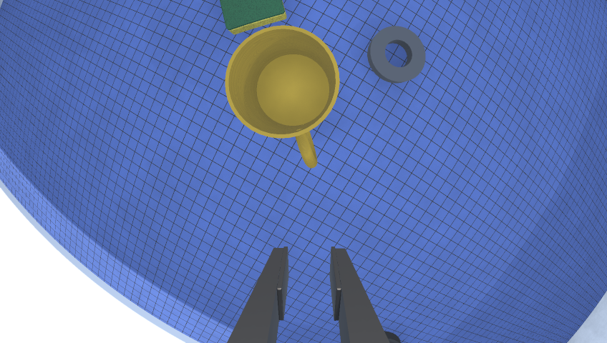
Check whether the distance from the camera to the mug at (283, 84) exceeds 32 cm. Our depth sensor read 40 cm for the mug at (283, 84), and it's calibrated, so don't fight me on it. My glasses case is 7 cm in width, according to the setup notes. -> Yes.
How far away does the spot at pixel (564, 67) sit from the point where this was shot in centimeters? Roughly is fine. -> About 36 cm.
